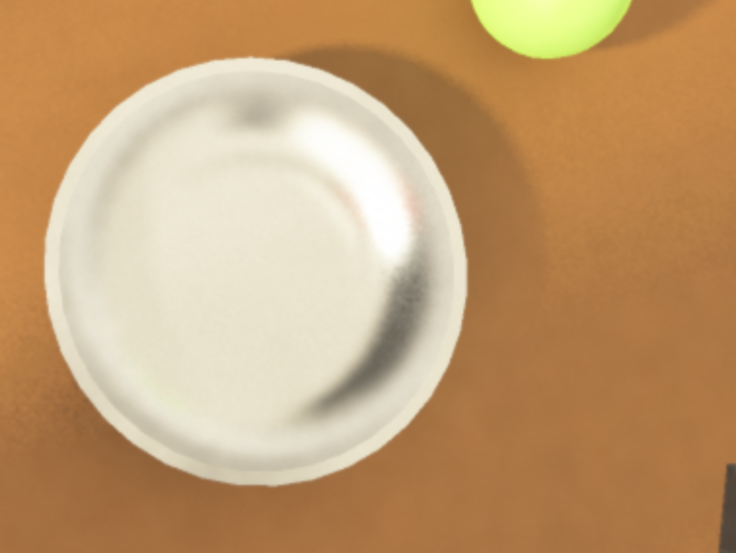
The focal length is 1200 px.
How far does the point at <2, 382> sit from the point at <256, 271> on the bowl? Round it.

Just about 6 centimetres.

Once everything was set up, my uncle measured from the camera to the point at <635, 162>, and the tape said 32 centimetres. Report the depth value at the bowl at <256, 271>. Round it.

28 centimetres from the camera.

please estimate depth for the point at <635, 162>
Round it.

I'll go with the given 32 centimetres.

